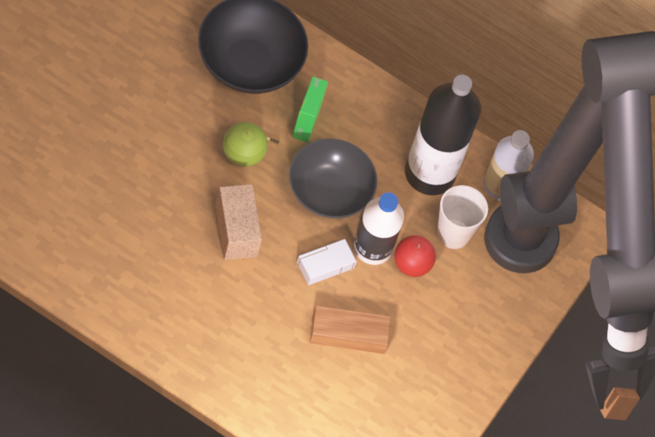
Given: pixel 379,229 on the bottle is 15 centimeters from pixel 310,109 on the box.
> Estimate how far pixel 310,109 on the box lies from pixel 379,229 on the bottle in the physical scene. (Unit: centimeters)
15
